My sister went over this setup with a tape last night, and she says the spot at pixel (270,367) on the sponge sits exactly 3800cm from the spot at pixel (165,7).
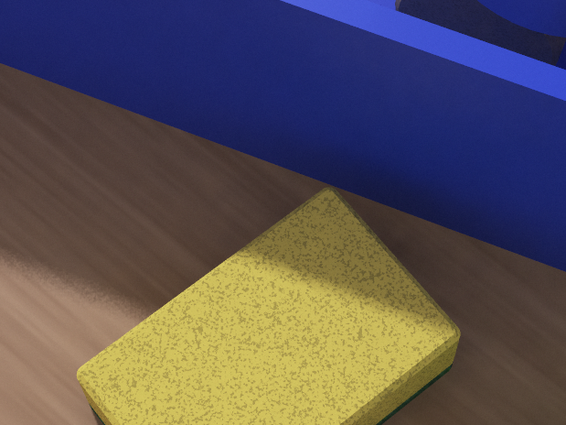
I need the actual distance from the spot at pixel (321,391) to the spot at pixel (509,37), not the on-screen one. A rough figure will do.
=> 15cm.
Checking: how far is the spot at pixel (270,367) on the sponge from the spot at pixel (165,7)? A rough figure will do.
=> 3800cm can't be right. It looks like about 12cm.
